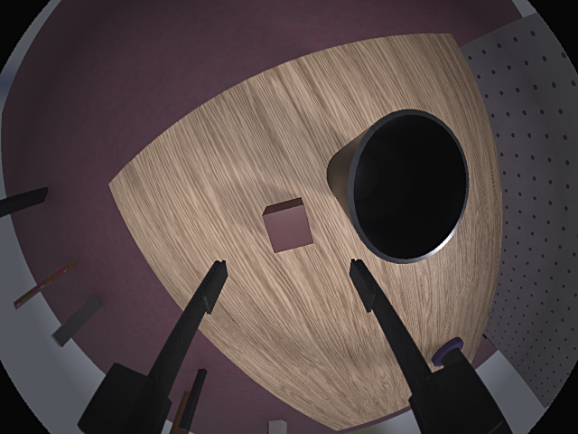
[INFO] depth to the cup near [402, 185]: 6.1 inches
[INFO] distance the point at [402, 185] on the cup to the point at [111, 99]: 60.2 inches
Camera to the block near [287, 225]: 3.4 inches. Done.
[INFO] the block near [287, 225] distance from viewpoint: 3.4 inches
